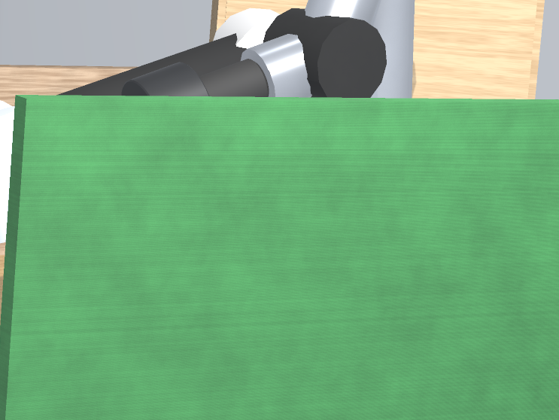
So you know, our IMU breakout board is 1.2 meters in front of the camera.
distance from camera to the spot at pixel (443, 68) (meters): 2.97
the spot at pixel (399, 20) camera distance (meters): 2.56
